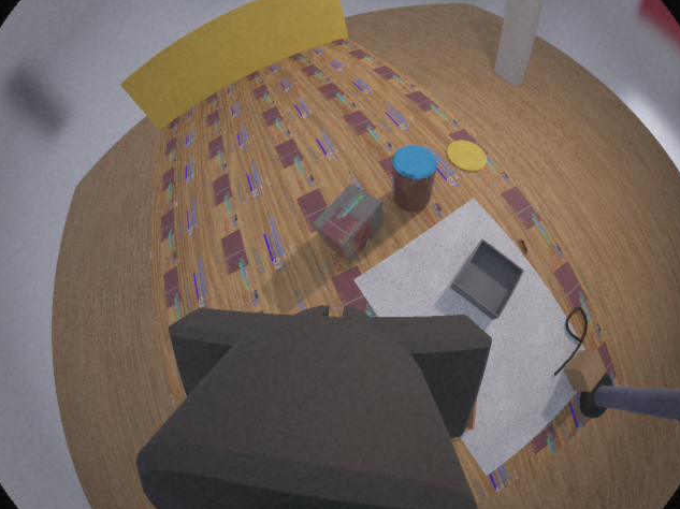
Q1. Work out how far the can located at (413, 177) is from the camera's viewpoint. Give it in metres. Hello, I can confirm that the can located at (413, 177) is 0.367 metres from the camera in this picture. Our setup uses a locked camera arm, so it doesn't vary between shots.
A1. 0.367

